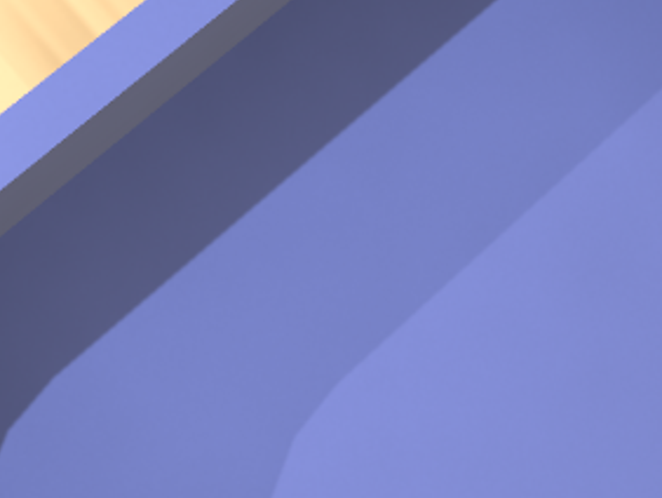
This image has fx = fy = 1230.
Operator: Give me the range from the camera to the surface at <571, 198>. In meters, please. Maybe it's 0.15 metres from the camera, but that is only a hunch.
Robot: 0.192 metres
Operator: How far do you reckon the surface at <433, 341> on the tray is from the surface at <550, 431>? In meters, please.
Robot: 0.022 metres
